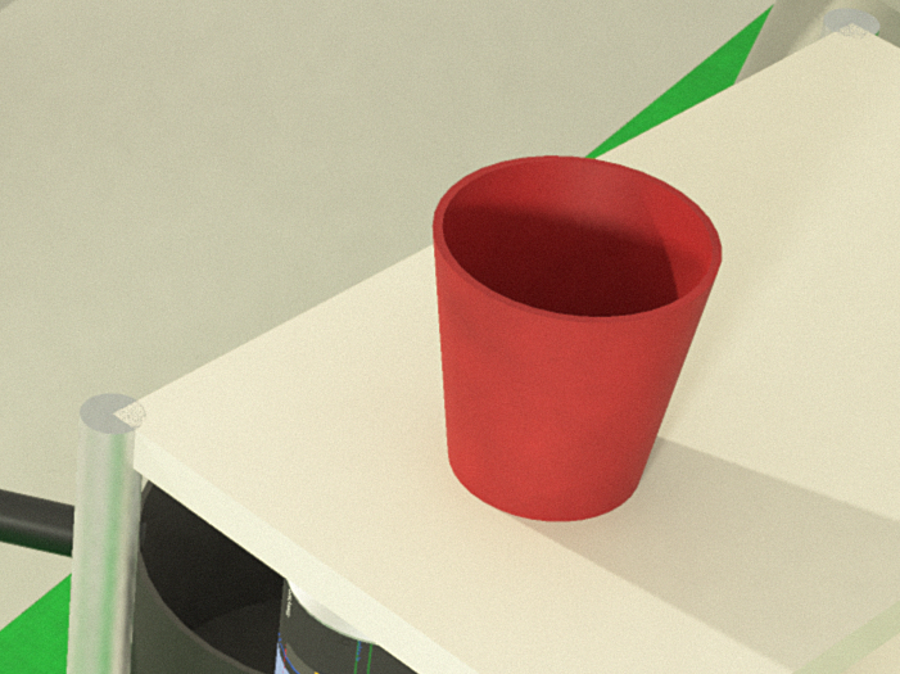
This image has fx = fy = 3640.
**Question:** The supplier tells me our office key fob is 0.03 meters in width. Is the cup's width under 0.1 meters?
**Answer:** yes

